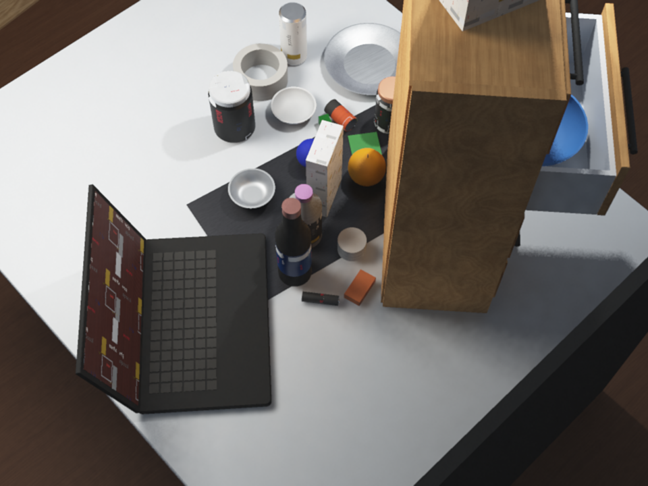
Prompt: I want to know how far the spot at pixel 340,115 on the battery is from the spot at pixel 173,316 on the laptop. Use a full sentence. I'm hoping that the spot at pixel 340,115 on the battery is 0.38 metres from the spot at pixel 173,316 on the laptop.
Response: Measured point to point, the spot at pixel 340,115 on the battery and the spot at pixel 173,316 on the laptop are 0.509 metres apart.

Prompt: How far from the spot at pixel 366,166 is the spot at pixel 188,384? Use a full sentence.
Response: In the real scene, the spot at pixel 188,384 and the spot at pixel 366,166 are separated by 0.505 metres, point to point.

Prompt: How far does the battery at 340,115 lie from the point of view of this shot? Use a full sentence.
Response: The distance between the lens and the battery at 340,115 is 1.822 metres.

